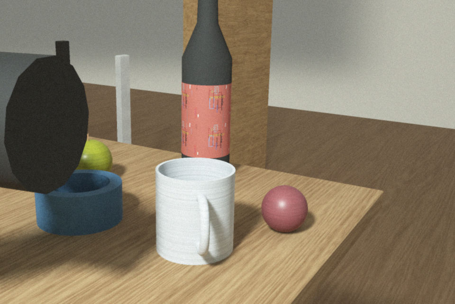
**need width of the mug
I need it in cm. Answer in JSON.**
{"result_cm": 8.4}

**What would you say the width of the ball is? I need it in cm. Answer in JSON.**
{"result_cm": 5.5}

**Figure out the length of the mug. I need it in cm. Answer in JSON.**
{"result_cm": 12.6}

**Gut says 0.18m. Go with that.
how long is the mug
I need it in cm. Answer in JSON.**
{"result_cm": 12.6}

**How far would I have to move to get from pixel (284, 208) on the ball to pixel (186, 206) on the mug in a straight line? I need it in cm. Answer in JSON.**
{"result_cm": 13.3}

